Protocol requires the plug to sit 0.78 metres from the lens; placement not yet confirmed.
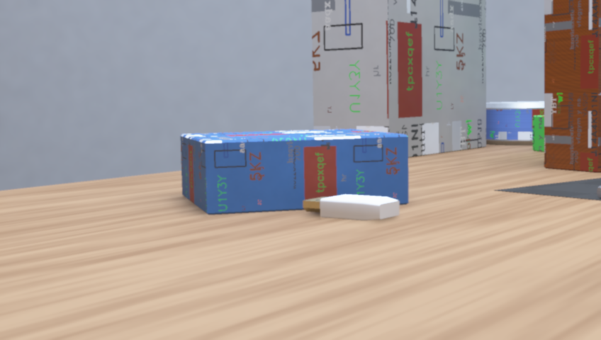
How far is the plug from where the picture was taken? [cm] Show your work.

Physical size ~ 3.7 cm
Edge pixels: (302, 204), (399, 210)
Size in pixels = sqrt((399 - 302)**2 + (210 - 204)**2) = 97 px
Focal length ~ 920 px
Distance = focal length * physical size / size in pixels = 920 * 3.7 / 97 = 35.1 cm
